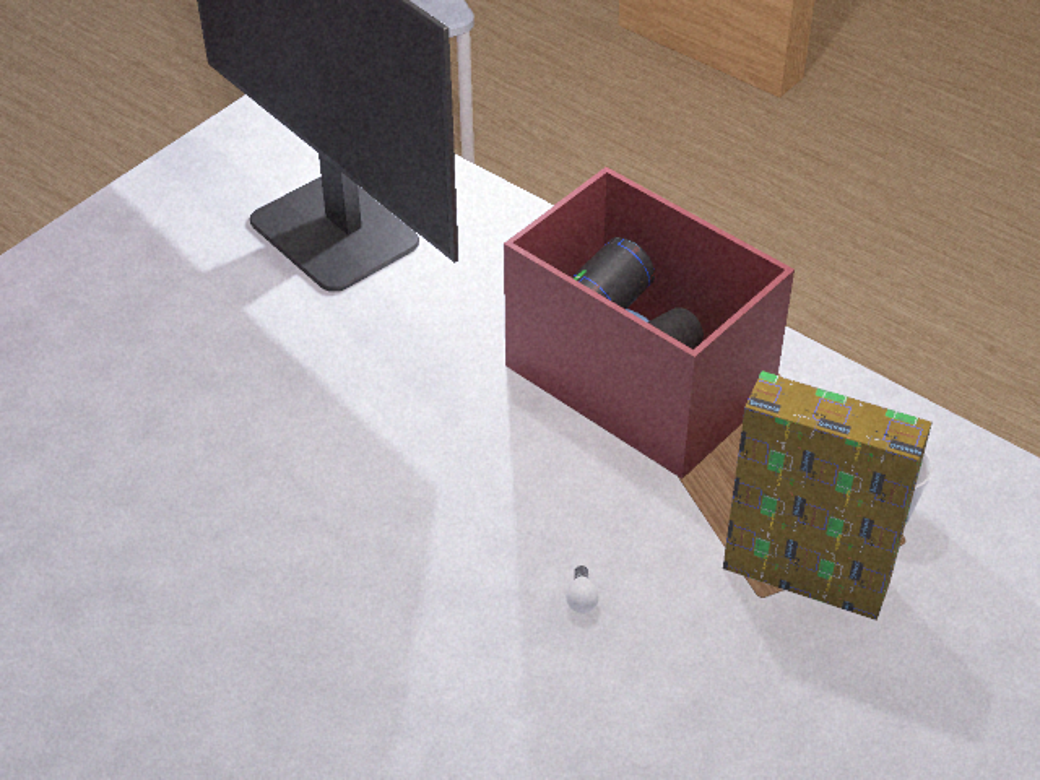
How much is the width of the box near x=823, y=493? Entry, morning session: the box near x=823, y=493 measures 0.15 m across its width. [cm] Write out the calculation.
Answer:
Physical size ~ 15.0 cm (as stated)
Answer: 15.0 cm
